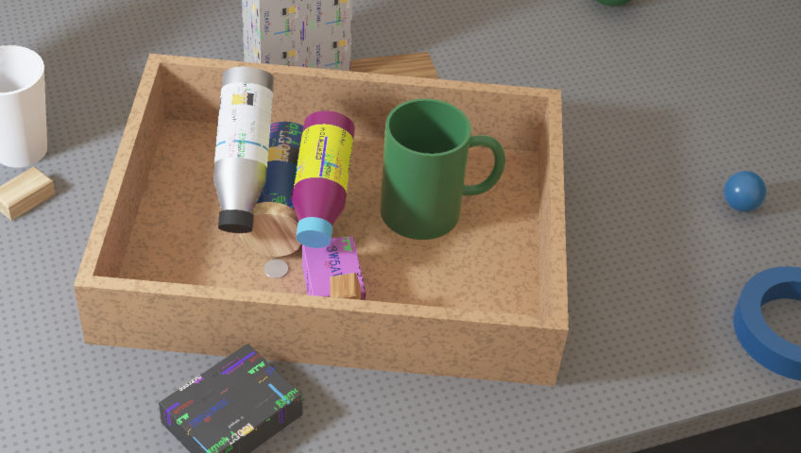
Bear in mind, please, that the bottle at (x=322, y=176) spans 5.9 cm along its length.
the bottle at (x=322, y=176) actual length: 5.9 cm
